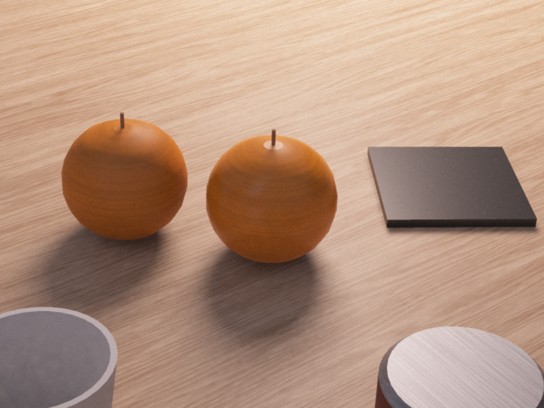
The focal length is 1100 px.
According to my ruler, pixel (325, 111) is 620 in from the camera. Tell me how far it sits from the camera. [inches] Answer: I think there's been a mix-up: it looks like 34.1 in, not 620 in.
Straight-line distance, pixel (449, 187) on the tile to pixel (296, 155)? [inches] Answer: 5.9 in.
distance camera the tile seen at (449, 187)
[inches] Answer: 29.8 in.
